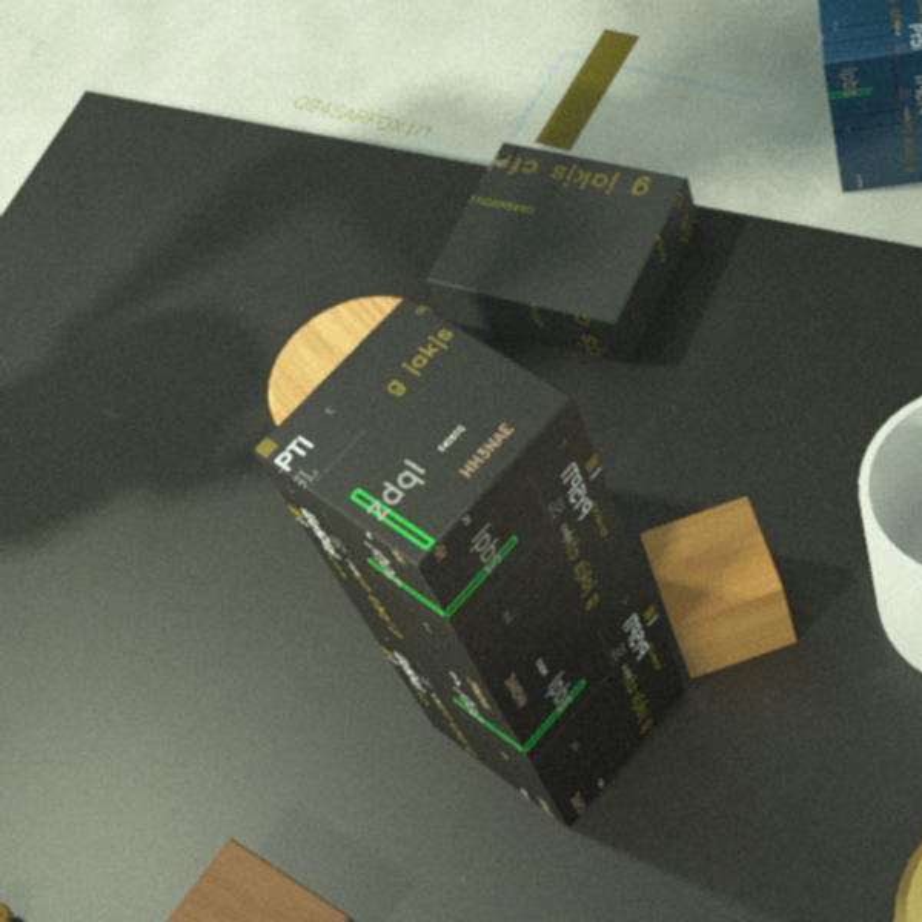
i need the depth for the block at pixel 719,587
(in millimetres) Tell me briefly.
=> That's 681 millimeters.
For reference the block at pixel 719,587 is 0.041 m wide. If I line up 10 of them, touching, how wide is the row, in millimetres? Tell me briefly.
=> Going by the figure you gave, it's 410 millimeters.
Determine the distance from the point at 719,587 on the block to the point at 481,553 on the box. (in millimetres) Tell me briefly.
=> 154 millimeters
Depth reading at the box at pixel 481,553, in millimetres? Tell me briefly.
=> It's 553 millimeters away.
